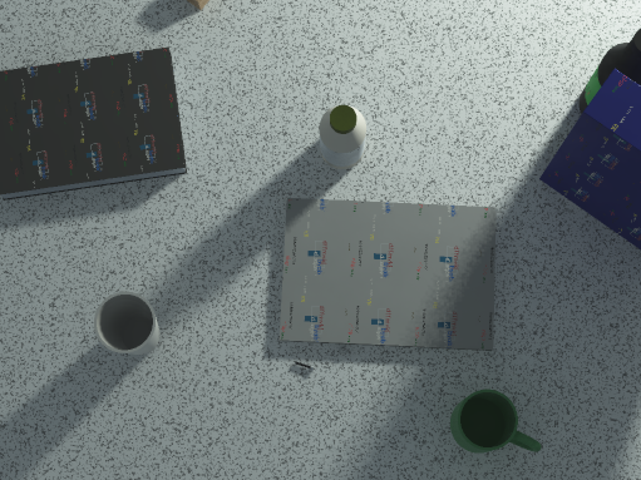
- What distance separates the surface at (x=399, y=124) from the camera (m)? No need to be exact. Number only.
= 1.6
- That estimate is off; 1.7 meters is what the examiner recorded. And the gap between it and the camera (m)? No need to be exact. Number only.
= 1.7
